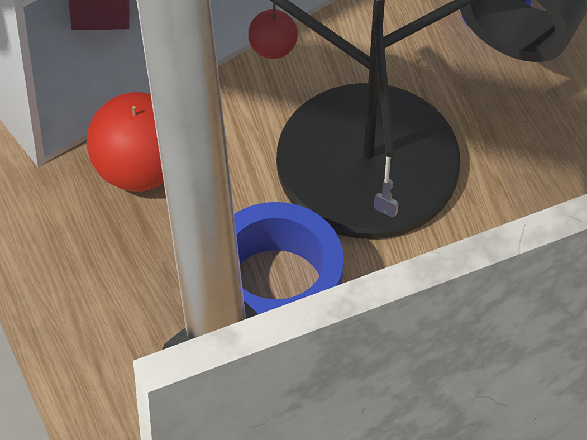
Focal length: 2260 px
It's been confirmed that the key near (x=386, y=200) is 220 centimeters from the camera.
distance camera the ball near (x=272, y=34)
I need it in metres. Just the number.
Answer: 2.31
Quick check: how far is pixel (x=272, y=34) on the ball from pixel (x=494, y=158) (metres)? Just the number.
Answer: 0.3
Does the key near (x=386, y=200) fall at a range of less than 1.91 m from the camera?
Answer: no
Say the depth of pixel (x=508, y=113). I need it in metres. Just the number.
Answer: 2.47
